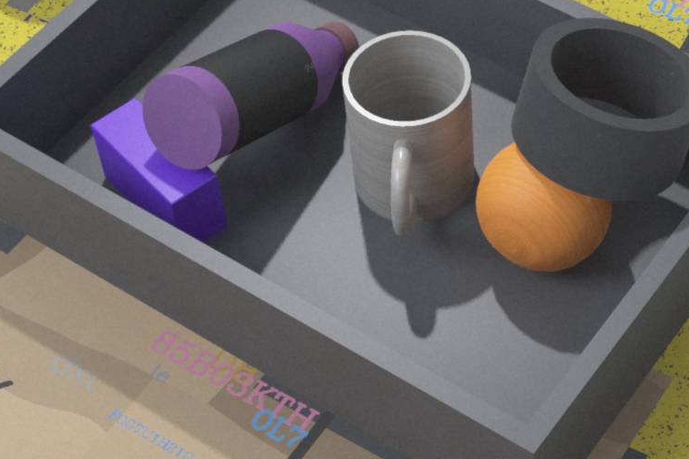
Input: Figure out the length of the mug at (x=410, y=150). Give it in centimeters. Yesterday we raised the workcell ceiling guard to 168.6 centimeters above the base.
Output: Approximately 10.7 centimeters.
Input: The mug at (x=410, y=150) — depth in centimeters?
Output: Approximately 100 centimeters.
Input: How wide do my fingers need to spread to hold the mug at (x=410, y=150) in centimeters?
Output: Approximately 6.7 centimeters.
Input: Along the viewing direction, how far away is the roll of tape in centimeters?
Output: Approximately 95.7 centimeters.
